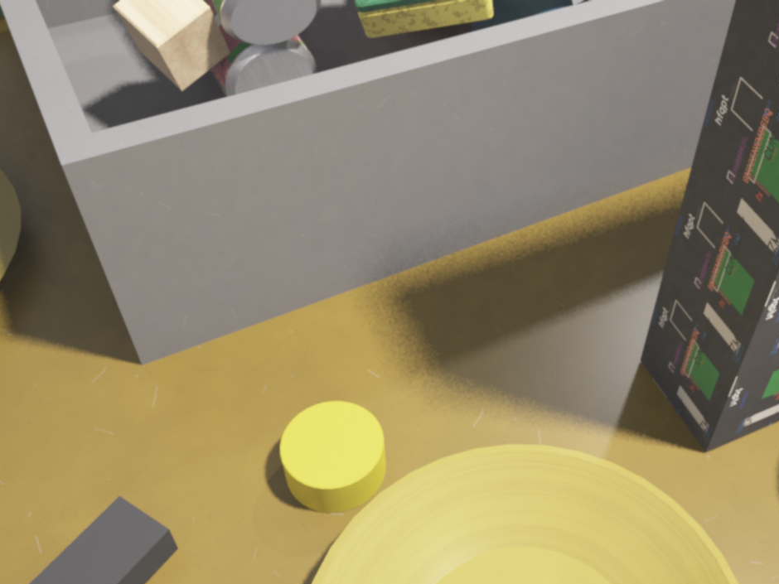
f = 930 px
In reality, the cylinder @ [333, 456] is 40 millimetres wide.
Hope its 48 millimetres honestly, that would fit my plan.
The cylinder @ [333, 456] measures 40 millimetres across.
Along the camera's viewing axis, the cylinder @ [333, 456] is 376 millimetres out.
